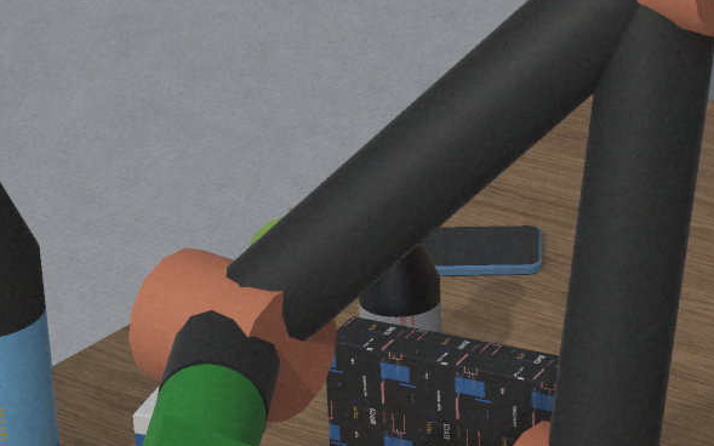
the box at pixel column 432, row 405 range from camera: 1.66 meters
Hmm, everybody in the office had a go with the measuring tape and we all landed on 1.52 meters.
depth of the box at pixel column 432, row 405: 1.52 meters
